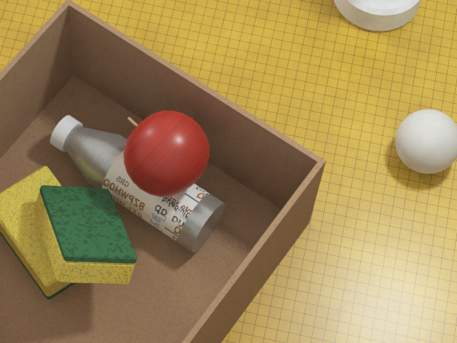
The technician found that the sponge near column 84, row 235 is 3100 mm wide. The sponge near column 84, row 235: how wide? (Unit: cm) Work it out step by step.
3100 mm can't be right, so I'll go by the picture.
Distance ≈ 114.3 cm
Edges: (46, 247), (122, 221)
Apparent span = √((122 − 46)² + (247 − 221)²) = 80 px
Focal length ≈ 1400 px
Physical span = distance × apparent span / focal length = 114.3 × 80 / 1400 = 6.5 cm
